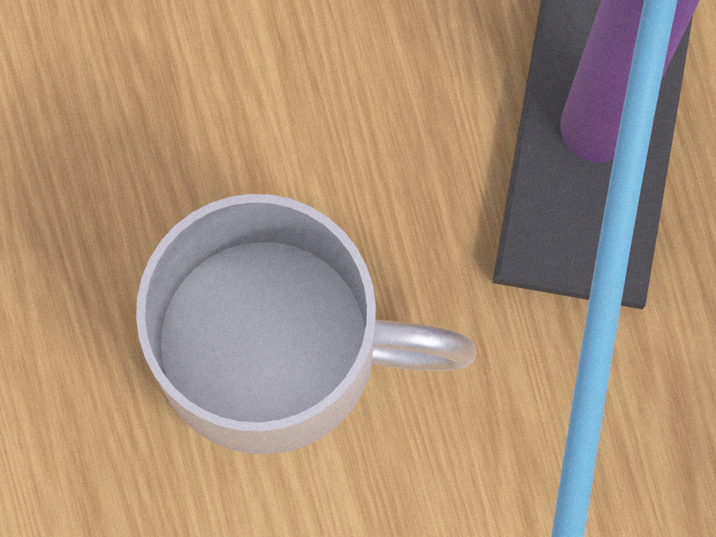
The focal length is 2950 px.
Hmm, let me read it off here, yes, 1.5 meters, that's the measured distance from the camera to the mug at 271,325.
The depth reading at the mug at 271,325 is 1.5 meters.
